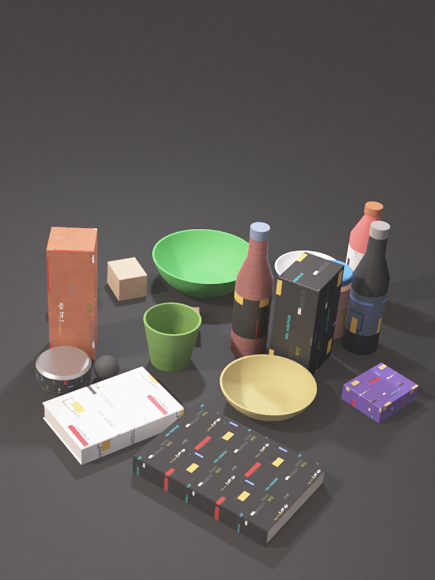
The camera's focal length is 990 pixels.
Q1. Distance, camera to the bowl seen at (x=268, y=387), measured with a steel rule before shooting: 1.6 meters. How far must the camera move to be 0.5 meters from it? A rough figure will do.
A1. That would be 1.1 meters.

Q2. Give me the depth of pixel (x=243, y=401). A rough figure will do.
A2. 1.6 meters.

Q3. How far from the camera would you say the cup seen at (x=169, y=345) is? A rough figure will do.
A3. 1.6 meters from the camera.

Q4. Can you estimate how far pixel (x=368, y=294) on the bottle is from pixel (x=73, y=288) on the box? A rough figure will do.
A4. It comes to 0.5 meters.

